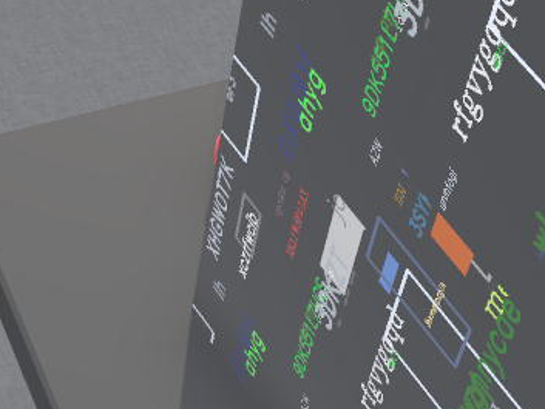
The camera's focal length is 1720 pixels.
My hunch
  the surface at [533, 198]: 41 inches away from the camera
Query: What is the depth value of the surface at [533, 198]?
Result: approximately 17.4 inches
